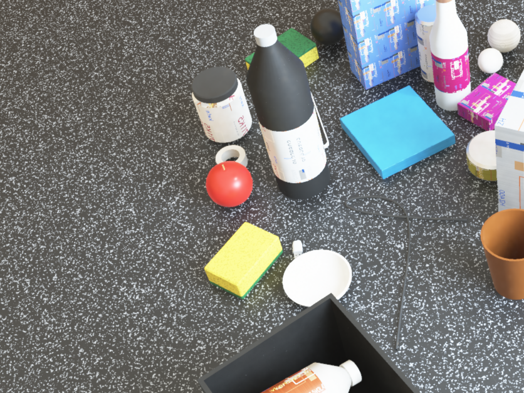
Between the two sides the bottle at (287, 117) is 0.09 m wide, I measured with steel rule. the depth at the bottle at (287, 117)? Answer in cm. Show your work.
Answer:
Real size: about 9.0 cm (from the question)
Edge pixels: (257, 118), (313, 104)
Apparent size = sqrt((313 - 257)^2 + (118 - 104)^2) = 58 px
Focal length: about 980 px
Distance from the camera = focal length * real size / apparent size = 980 * 9.0 / 58 = 152.1 cm
